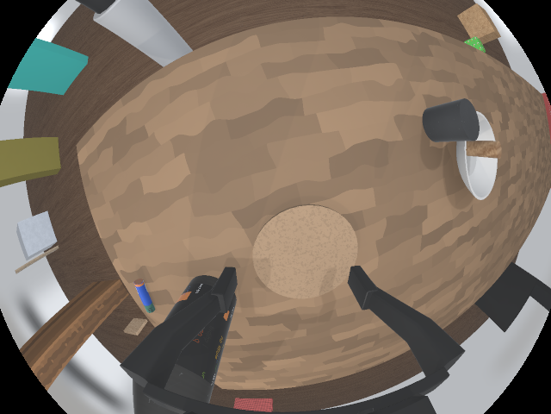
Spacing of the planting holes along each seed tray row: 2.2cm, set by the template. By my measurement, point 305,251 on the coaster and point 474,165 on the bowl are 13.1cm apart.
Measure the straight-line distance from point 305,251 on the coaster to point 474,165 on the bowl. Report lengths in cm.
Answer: 13.1cm
